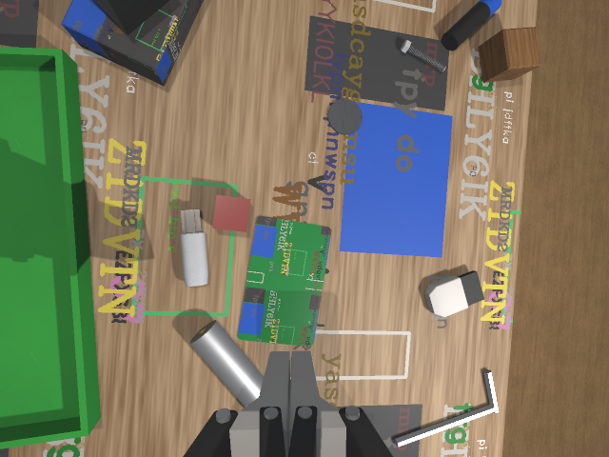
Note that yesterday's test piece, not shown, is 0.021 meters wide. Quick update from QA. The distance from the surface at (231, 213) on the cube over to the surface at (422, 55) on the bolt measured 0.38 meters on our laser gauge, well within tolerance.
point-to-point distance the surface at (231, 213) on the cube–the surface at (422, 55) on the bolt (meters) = 0.38
